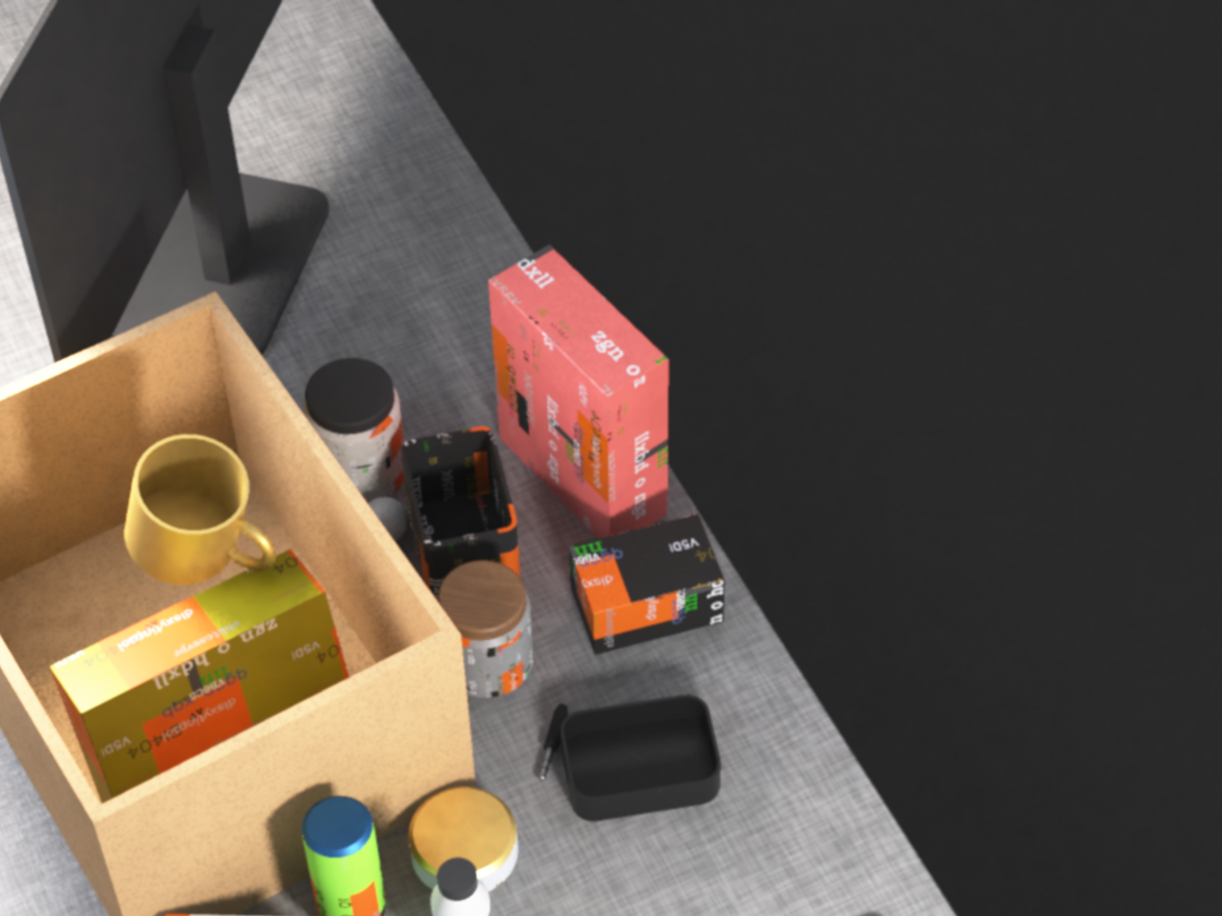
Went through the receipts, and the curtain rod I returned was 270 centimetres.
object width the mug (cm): 10
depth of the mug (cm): 222
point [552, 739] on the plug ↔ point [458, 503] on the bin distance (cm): 26
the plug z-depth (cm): 227
